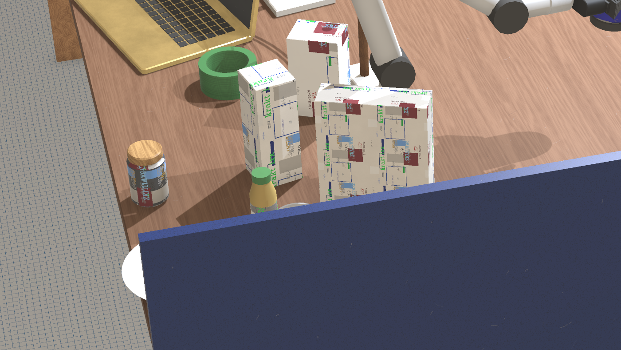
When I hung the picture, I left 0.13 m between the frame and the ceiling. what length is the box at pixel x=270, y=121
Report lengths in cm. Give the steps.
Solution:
Distance: about 317.4 cm
Opposite edges: (265, 62), (276, 185)
Span in pixels = sqrt((276 - 265)^2 + (185 - 62)^2) = 123 px
Focal length: about 1960 px
Physical span = distance * span in pixels / focal length = 317.4 * 123 / 1960 = 19.9 cm
